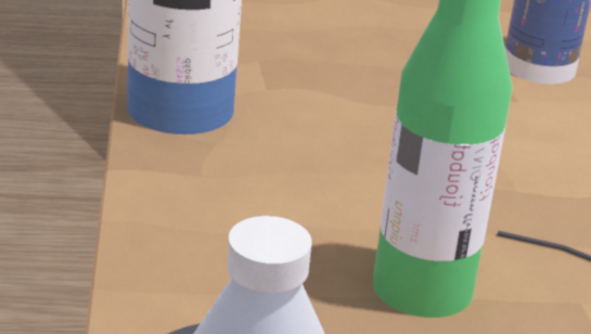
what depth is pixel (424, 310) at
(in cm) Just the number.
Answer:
76.3
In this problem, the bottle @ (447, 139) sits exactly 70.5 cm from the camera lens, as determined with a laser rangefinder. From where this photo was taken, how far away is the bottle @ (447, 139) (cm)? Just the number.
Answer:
70.5
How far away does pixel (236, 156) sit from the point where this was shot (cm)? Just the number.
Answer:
90.2
